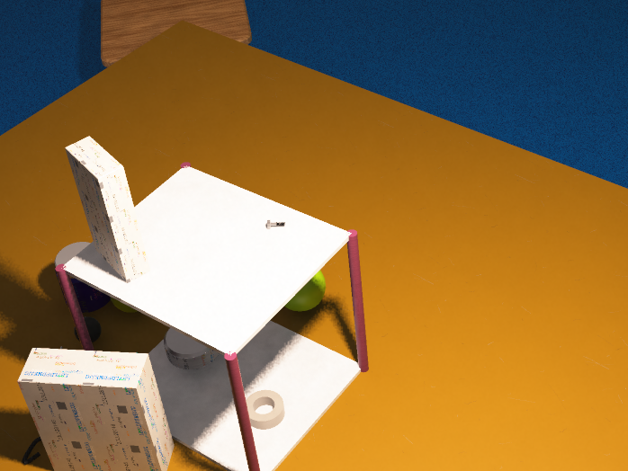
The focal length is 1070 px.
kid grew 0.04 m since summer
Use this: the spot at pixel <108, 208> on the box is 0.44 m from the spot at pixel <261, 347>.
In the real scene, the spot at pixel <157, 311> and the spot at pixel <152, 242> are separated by 0.14 m, point to point.
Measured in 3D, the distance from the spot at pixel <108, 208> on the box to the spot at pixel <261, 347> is 0.44 m.
